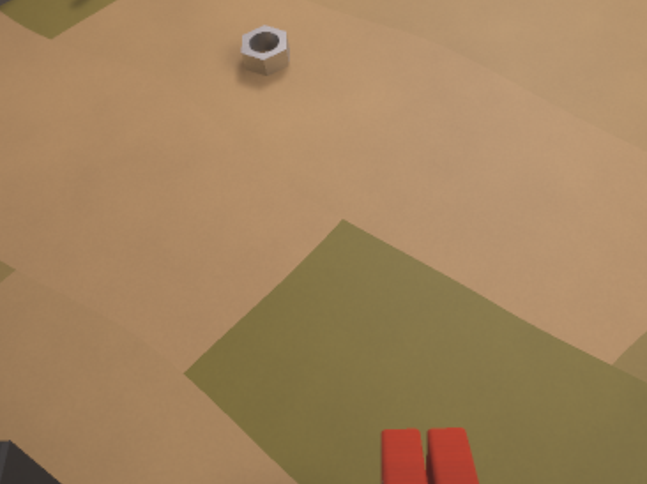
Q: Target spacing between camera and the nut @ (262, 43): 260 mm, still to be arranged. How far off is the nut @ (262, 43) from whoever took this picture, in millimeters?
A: 236
